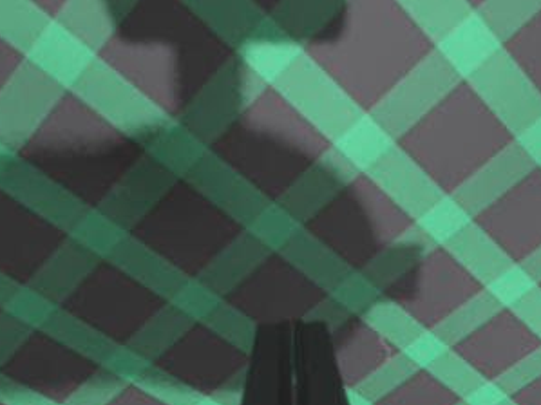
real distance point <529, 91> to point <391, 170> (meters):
0.04
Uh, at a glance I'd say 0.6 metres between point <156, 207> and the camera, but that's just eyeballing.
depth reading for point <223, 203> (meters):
0.12
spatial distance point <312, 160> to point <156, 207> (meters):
0.04
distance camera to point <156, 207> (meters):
0.12
